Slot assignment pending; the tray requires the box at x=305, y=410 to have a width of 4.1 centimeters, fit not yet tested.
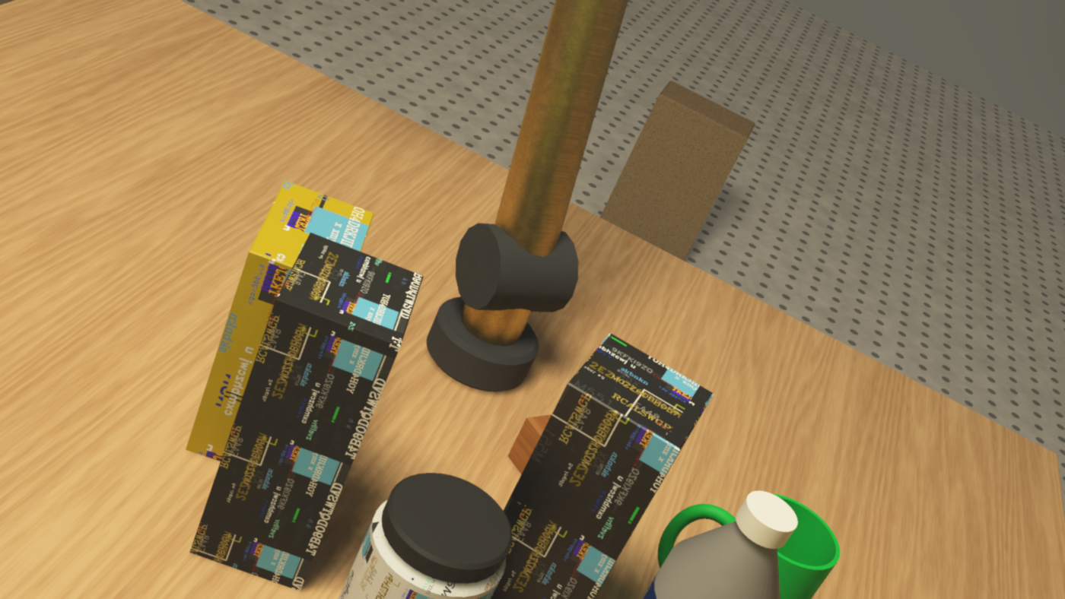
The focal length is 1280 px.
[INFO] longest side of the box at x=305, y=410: 20.5 centimeters
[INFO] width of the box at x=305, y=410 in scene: 6.8 centimeters
